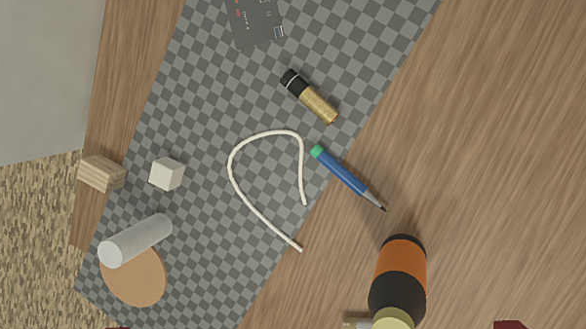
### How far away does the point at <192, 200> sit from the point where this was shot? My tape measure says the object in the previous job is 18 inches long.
~18.3 inches

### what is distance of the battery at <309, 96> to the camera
~14.8 inches

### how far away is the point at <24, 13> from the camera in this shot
~24.8 inches

